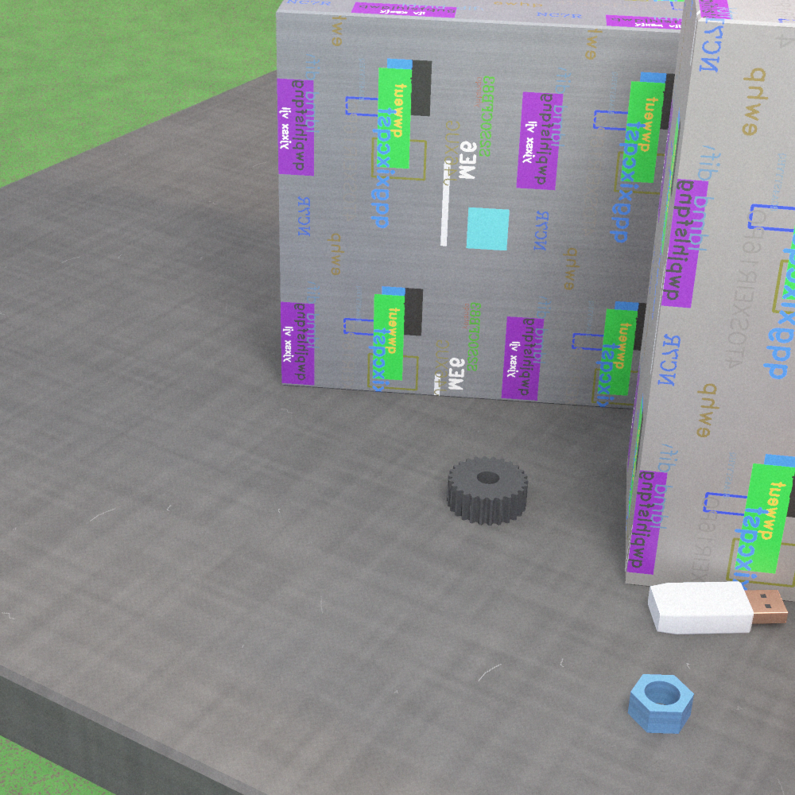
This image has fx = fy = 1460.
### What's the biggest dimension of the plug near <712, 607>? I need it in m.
0.043

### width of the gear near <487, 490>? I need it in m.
0.028

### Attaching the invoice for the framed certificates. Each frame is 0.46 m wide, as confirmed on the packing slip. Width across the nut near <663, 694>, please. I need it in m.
0.018

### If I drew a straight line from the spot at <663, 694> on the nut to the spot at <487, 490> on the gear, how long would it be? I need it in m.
0.107

